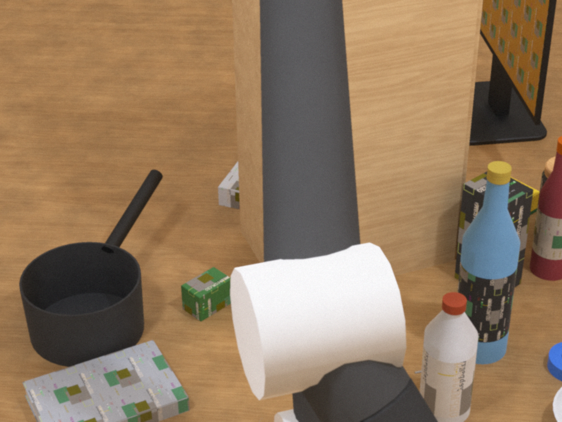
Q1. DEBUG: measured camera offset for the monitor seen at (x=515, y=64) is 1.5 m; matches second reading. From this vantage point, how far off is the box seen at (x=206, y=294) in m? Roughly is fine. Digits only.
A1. 1.3

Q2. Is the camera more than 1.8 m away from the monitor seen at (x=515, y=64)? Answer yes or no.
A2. No

